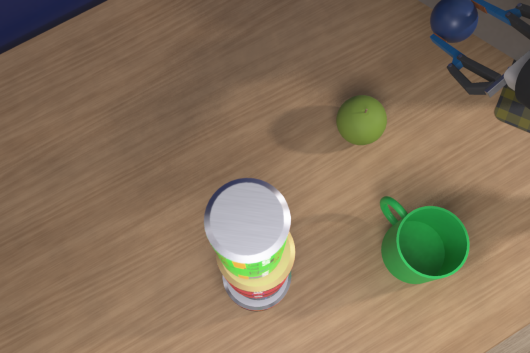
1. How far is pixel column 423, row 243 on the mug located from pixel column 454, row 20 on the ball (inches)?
11.6 in.
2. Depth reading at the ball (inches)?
27.6 in.
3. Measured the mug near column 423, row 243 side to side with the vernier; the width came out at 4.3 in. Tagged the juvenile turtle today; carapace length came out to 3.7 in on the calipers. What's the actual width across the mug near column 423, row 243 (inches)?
4.3 in.
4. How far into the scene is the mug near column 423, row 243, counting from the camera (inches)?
31.4 in.
